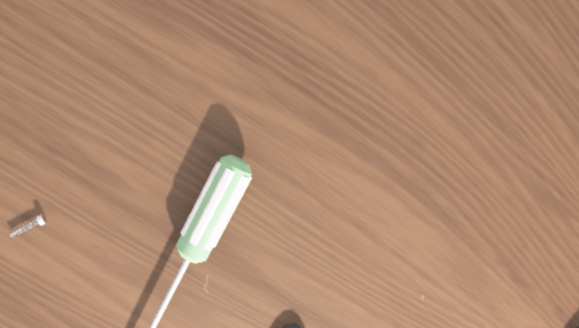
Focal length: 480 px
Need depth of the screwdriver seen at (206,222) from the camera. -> 0.216 m
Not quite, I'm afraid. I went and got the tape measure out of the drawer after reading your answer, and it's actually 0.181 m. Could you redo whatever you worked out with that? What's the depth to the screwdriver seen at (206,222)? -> 0.181 m
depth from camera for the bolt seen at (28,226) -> 0.176 m
